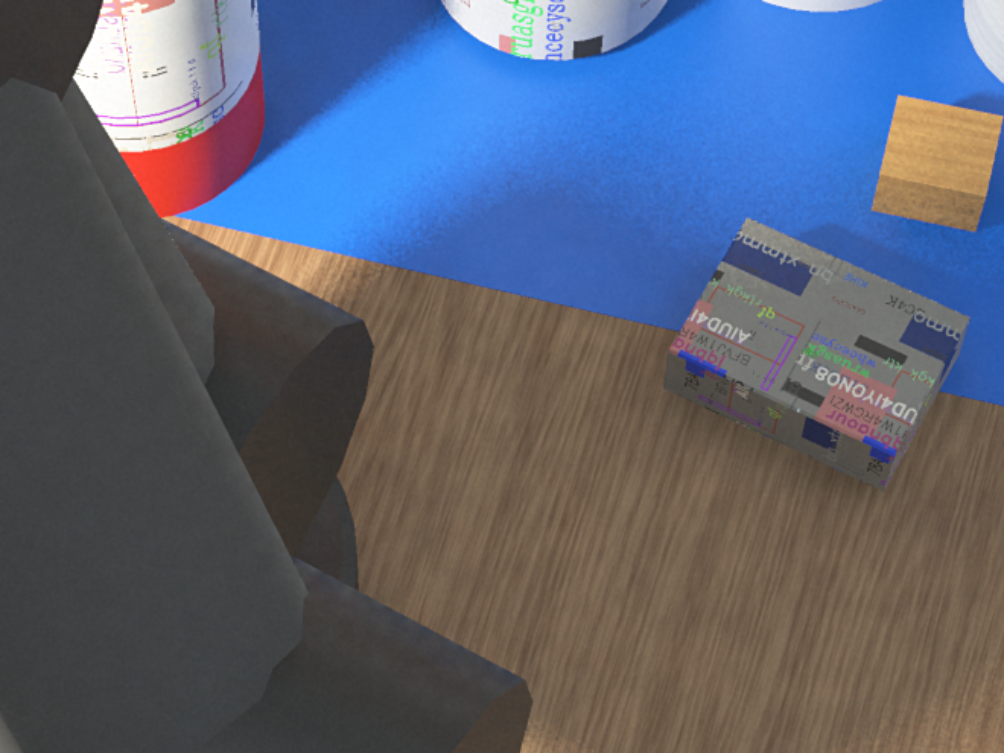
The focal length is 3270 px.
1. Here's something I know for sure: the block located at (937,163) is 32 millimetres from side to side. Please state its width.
32 millimetres
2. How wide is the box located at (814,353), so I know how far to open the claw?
~75 millimetres
